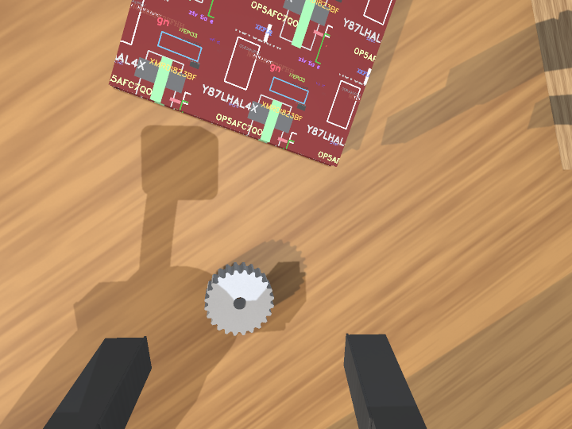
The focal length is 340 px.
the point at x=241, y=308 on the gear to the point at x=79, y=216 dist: 9.8 centimeters
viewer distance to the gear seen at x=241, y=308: 18.9 centimeters
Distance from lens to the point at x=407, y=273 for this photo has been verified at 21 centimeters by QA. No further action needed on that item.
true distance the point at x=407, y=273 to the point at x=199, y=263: 12.3 centimeters
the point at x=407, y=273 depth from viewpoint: 21 centimeters
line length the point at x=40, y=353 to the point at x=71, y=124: 12 centimeters
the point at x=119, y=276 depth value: 18.1 centimeters
